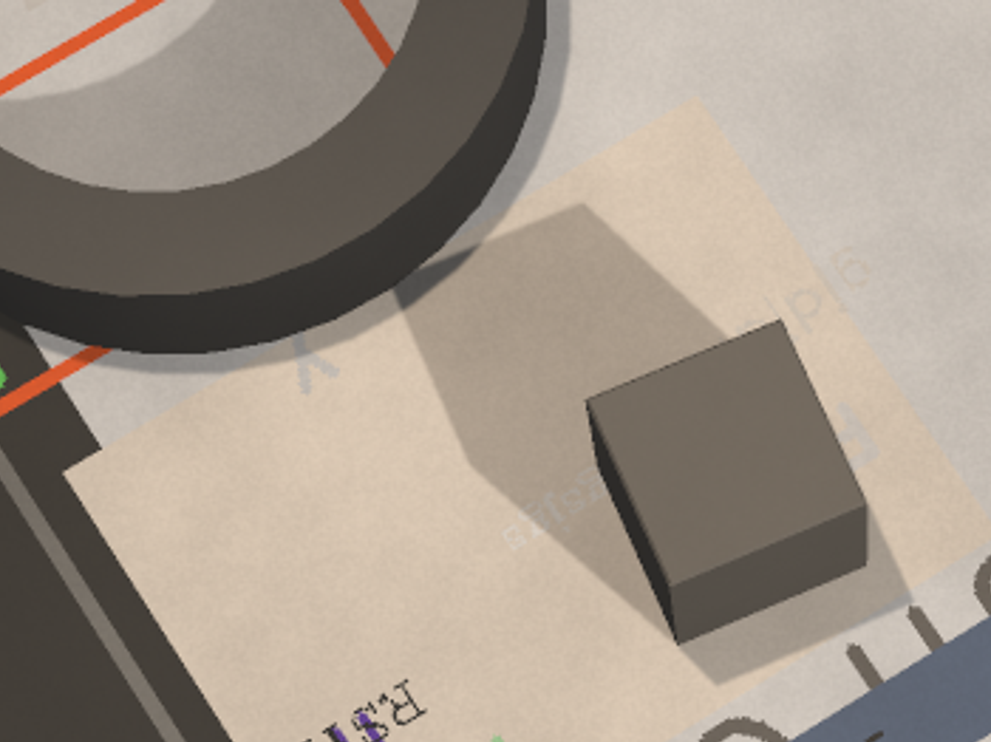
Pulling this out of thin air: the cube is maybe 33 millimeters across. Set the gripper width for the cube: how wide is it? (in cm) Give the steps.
Distance from the camera ≈ 60.1 cm
Edges: (622, 526), (834, 437)
Size in the image = sqrt((834 - 622)^2 + (526 - 437)^2) = 230 px
Focal length ≈ 4330 px
Physical size = distance from the camera * size in the image / focal length = 60.1 * 230 / 4330 = 3.2 cm
